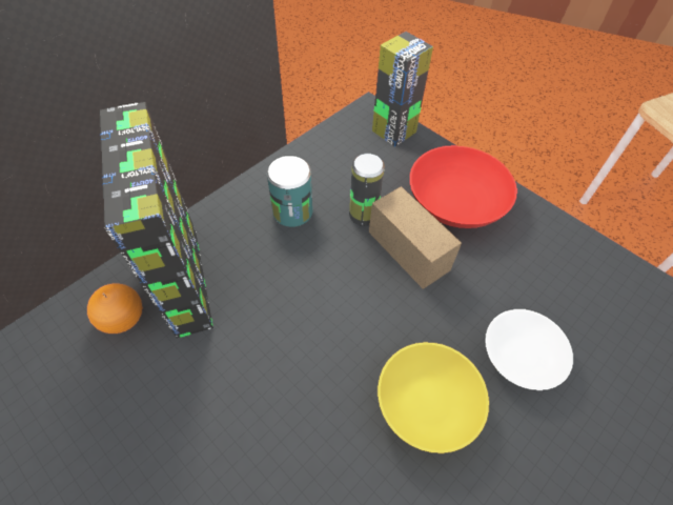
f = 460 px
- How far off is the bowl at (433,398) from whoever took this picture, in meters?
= 0.669
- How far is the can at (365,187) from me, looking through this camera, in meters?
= 0.762
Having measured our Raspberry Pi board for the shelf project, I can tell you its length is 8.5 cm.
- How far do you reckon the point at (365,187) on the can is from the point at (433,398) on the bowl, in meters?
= 0.342
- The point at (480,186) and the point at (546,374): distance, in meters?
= 0.373
